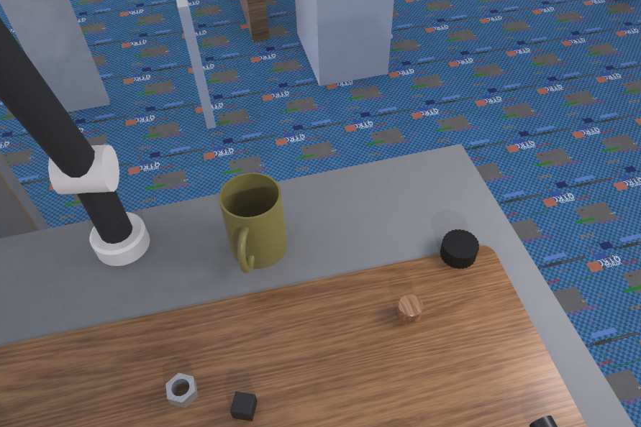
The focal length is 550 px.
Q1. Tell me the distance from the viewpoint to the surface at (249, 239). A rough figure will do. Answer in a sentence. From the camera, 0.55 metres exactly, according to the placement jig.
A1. That's 0.55 metres.

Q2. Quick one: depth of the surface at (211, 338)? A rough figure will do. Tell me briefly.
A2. 0.54 metres.

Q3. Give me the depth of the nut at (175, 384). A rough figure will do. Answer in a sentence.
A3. That's 0.5 metres.

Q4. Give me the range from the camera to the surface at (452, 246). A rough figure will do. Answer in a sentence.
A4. The depth is 0.58 metres.

